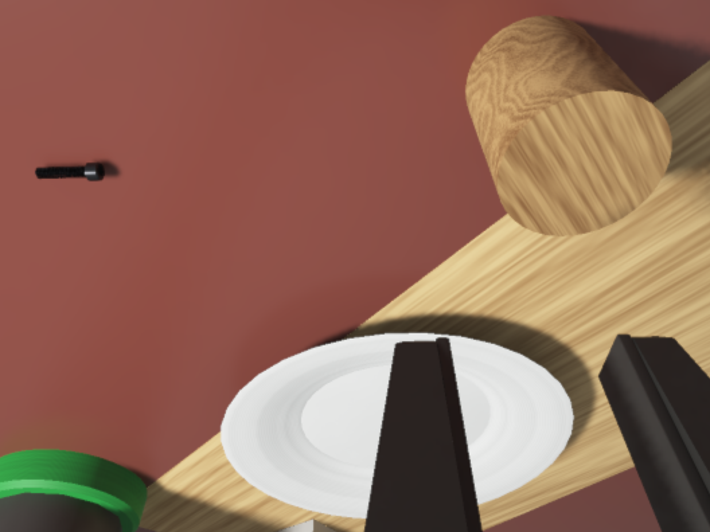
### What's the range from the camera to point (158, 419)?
Roughly 0.291 meters.

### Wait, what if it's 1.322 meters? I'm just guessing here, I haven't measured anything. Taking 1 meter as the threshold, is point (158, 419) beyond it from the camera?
No.

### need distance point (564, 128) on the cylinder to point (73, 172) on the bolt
Roughly 0.153 meters.

